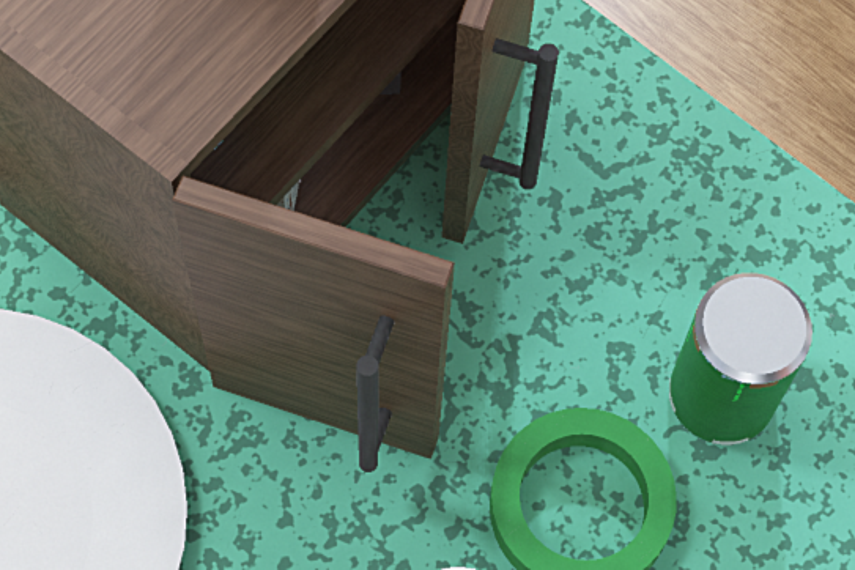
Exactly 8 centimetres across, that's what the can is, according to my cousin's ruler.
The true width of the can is 8 centimetres.
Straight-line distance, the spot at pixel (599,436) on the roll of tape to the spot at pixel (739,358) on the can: 16 centimetres.
